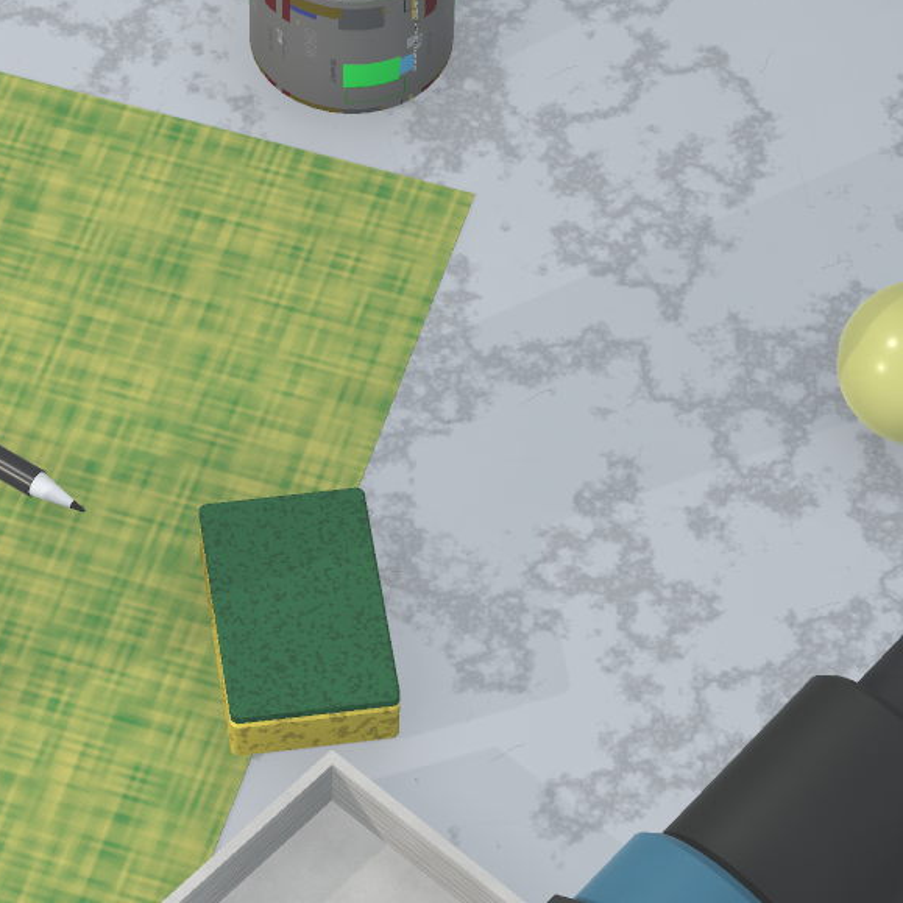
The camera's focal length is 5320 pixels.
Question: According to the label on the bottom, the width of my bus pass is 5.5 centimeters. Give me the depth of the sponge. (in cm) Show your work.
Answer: Actual size: about 6.8 cm
Endpoints: (212, 634), (383, 608)
Size in the image = sqrt((383 - 212)^2 + (634 - 608)^2) = 173 px
Depth = focal length * actual size / size in the image = 5320 * 6.8 / 173 = 209.1 cm
